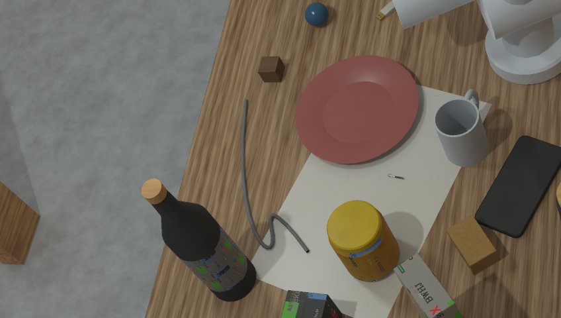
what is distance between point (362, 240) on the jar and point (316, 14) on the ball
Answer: 50 centimetres
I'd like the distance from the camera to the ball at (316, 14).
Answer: 179 centimetres
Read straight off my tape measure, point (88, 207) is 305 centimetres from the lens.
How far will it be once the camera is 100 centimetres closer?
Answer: 205 centimetres
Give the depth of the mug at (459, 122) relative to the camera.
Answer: 165 centimetres
